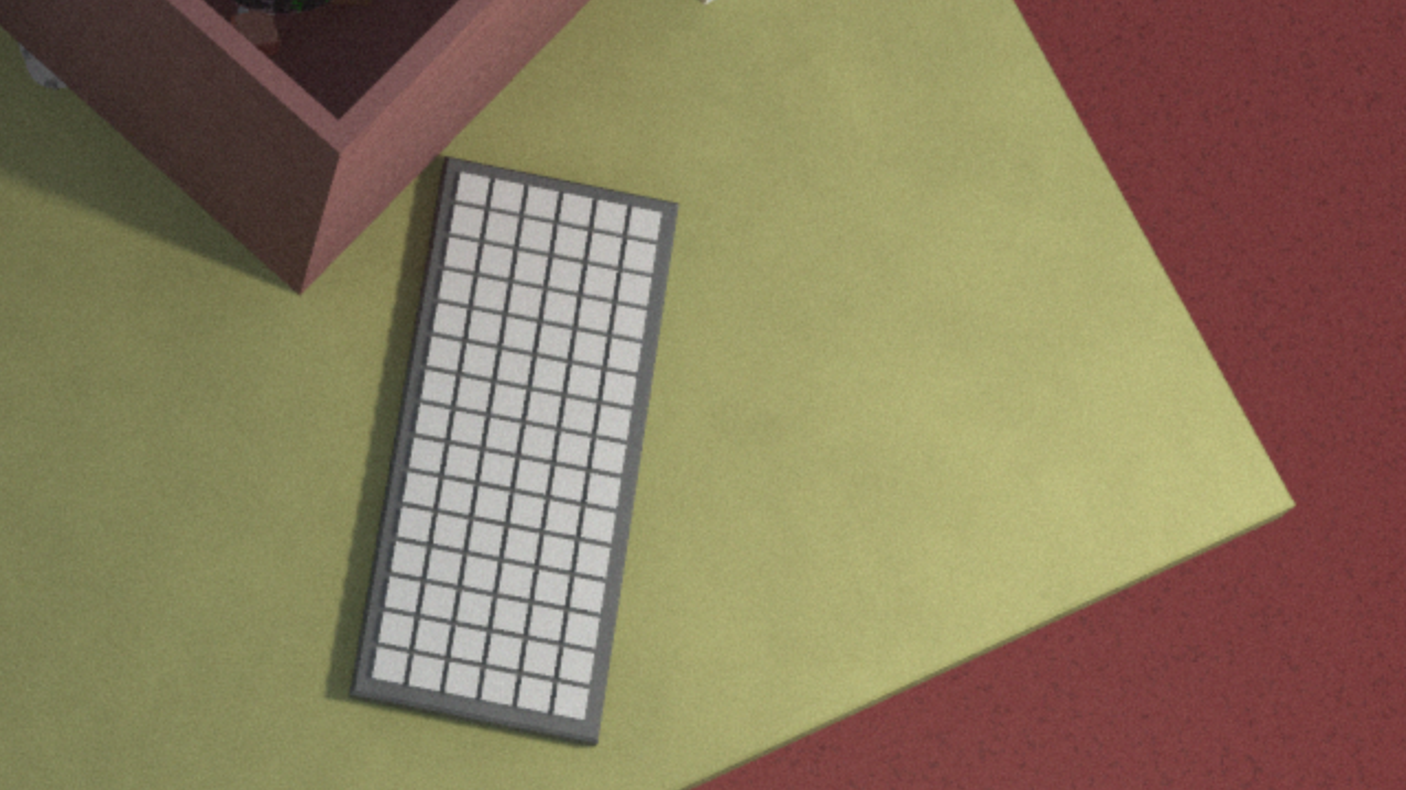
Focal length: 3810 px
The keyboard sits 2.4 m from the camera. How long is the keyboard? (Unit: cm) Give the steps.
Distance = 240.0 cm (your figure)
Edge pixels: (472, 722), (568, 181)
Size in pixels = √((568 − 472)² + (722 − 181)²) = 549 px
Actual size = distance × size in pixels / focal length = 240.0 × 549 / 3810 = 34.6 cm
